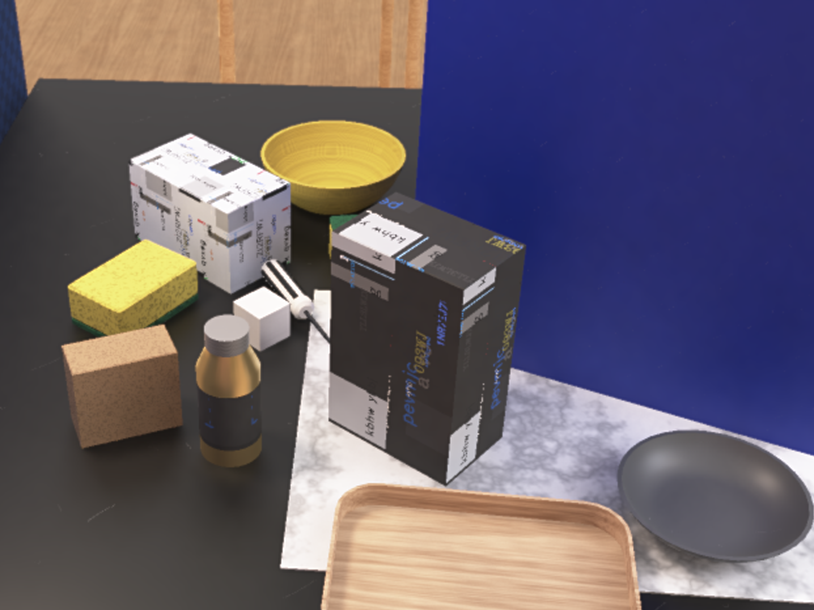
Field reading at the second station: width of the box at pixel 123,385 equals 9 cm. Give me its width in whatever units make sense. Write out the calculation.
Physical size ≈ 9.0 cm (your figure)
Answer: 9.0 cm
